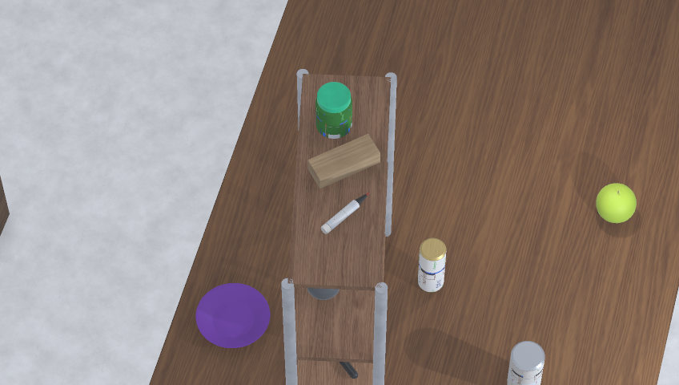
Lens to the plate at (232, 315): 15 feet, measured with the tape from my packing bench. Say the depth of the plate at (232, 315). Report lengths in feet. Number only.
15
